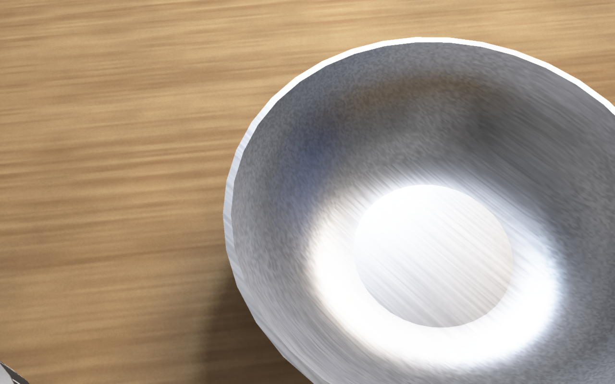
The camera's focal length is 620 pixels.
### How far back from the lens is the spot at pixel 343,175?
Estimated at 28.4 centimetres.

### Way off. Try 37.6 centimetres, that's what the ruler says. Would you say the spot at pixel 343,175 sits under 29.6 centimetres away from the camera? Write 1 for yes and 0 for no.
0

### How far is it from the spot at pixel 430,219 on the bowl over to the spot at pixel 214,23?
Straight line: 22.1 centimetres.

